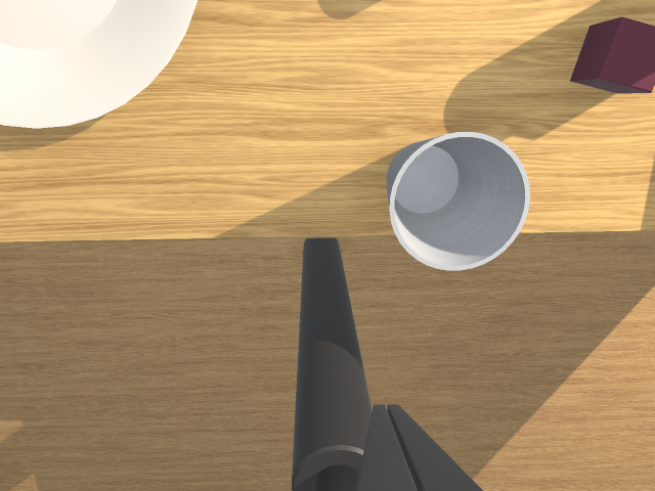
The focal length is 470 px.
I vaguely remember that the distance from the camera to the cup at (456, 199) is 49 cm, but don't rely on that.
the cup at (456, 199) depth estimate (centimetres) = 37.8
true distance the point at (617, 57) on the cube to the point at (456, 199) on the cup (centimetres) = 14.3
